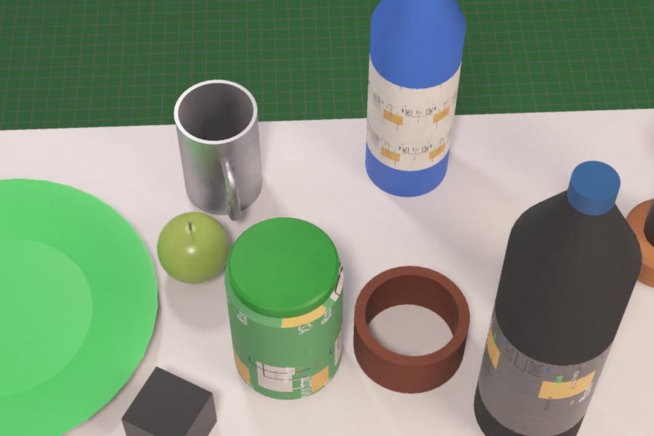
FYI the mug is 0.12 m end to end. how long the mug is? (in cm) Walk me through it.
True span = 12.0 cm (as stated)
There's nothing to calculate: the length is 12.0 cm.
